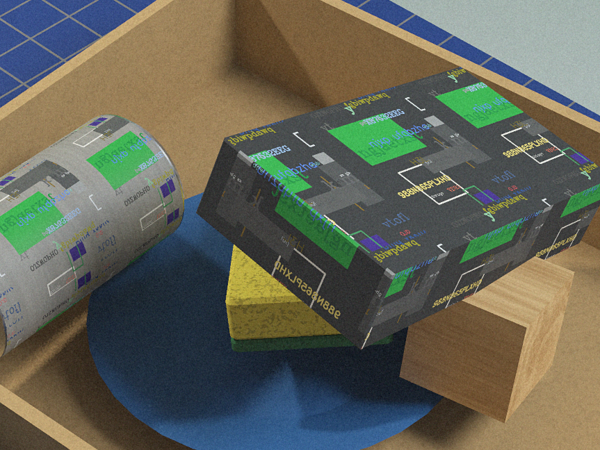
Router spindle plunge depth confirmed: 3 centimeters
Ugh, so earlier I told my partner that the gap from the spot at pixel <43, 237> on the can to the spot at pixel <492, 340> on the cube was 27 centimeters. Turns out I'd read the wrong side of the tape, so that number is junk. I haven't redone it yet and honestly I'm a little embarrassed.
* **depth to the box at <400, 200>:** 69 centimeters
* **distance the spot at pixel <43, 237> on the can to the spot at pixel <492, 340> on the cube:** 20 centimeters
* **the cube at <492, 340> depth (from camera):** 72 centimeters
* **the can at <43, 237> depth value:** 75 centimeters
